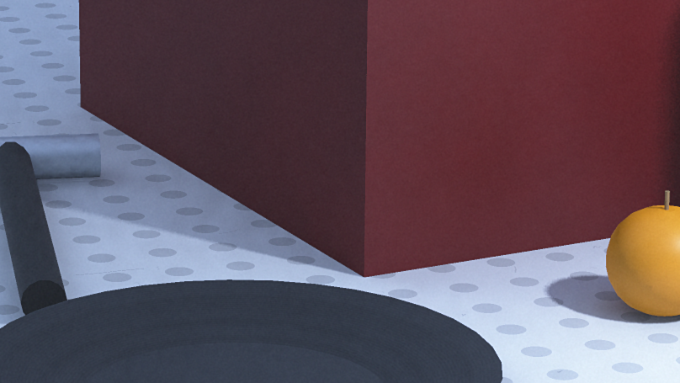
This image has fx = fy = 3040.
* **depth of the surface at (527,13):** 1.71 m
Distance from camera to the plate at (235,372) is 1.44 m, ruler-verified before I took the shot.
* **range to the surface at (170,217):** 1.69 m
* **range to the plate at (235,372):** 1.44 m
